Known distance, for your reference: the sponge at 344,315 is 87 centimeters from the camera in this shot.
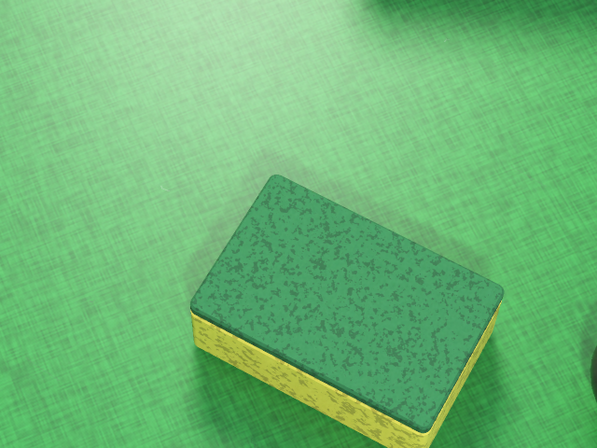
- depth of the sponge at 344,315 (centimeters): 87
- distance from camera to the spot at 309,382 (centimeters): 87.1
